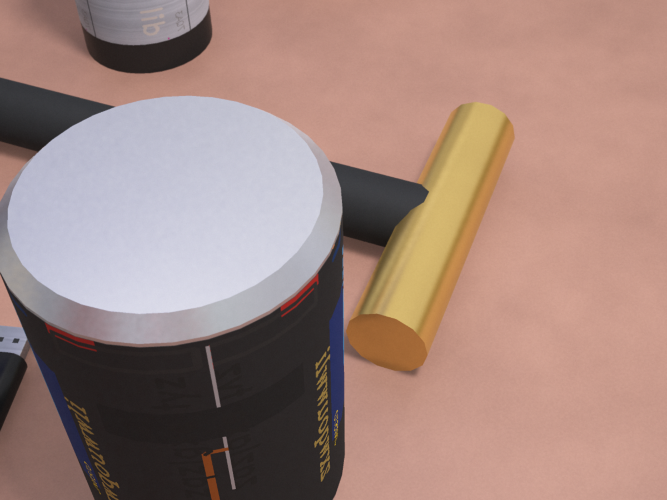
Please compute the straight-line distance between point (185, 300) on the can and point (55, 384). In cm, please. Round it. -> 5
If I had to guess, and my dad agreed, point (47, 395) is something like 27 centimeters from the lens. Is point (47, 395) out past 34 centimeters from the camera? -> no
